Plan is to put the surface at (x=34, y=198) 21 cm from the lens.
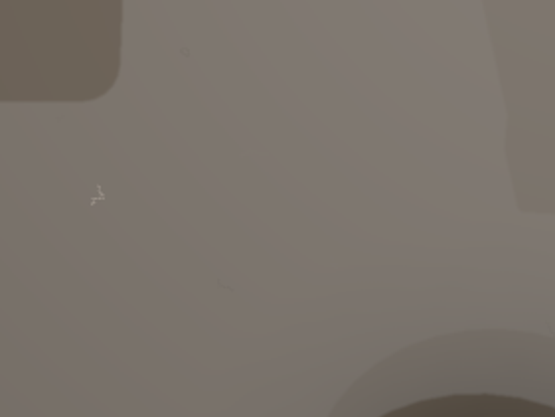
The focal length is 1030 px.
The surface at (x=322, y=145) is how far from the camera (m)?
0.203 m

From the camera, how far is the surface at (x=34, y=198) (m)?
0.216 m

